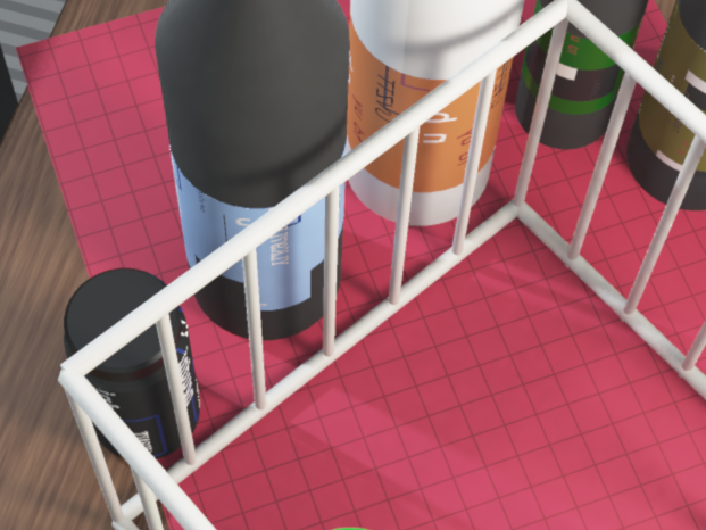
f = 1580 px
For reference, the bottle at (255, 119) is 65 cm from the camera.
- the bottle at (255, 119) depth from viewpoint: 65 cm.
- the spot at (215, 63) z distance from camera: 63.8 cm.
